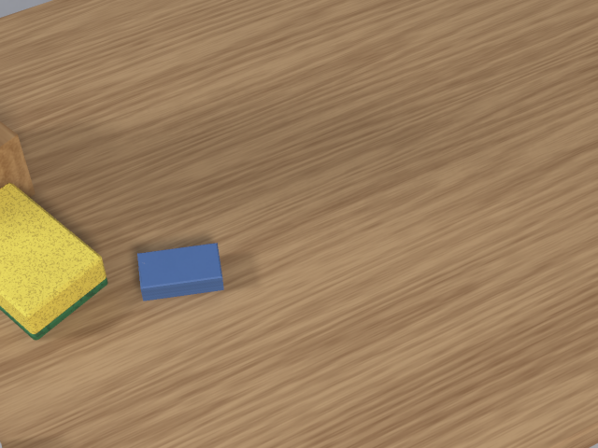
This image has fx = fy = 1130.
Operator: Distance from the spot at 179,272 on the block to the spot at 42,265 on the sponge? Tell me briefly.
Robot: ~0.084 metres
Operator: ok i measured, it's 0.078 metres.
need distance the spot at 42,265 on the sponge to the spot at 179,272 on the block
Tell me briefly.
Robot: 0.078 metres
